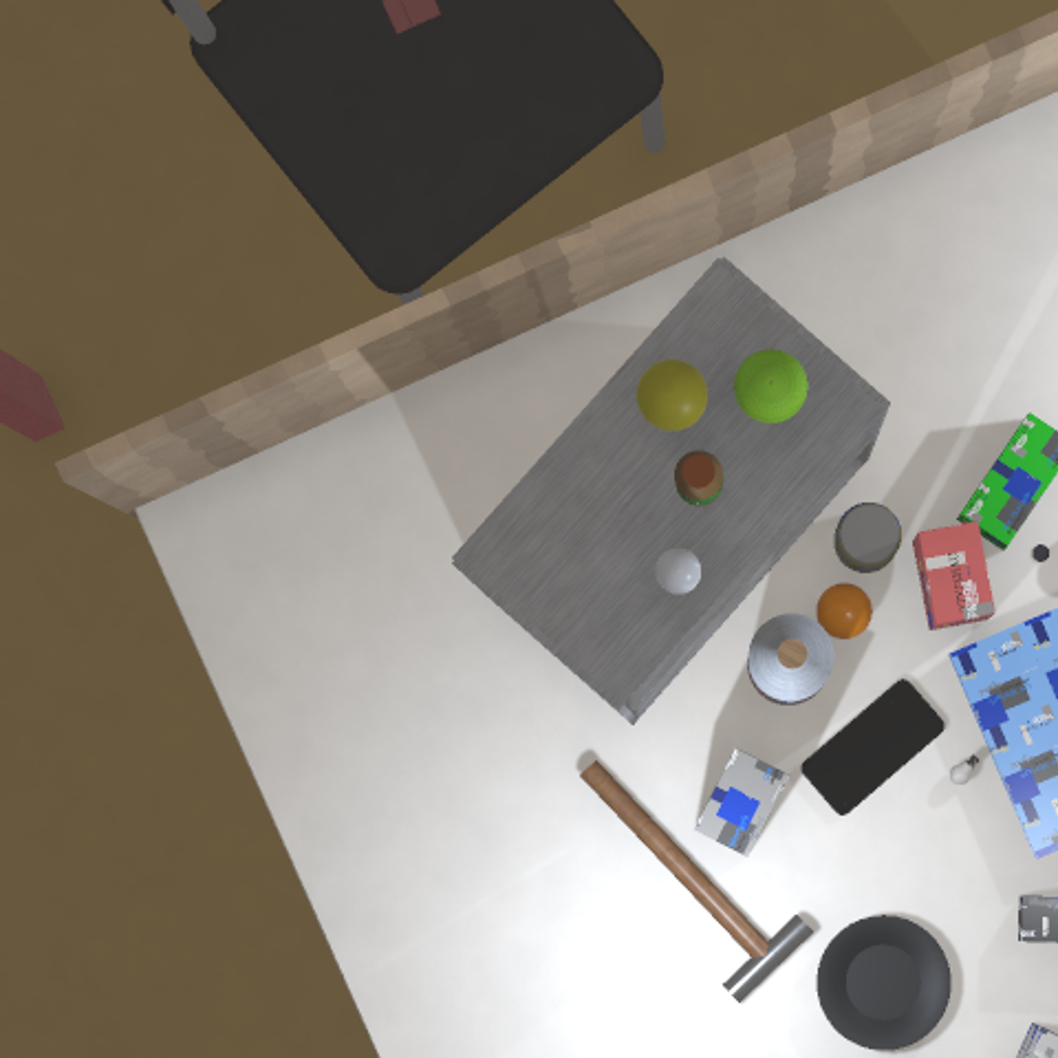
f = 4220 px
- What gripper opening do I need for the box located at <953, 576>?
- about 0.07 m
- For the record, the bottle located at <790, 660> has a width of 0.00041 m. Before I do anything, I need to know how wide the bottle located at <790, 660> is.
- Roughly 0.09 m. The 0.00041 m figure must have the wrong number or unit.
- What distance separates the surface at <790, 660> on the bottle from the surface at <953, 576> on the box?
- about 0.25 m
